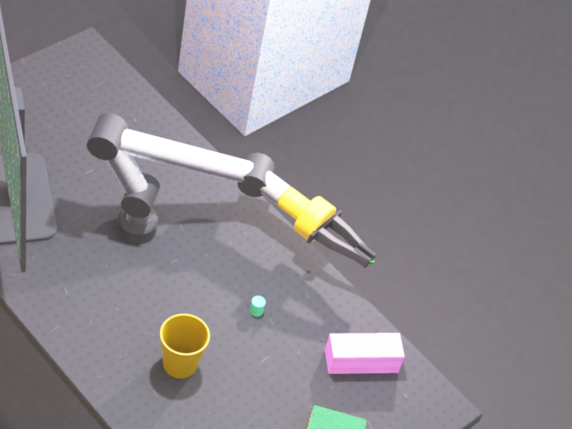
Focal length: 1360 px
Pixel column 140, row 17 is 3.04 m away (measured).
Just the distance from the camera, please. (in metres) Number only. 3.04
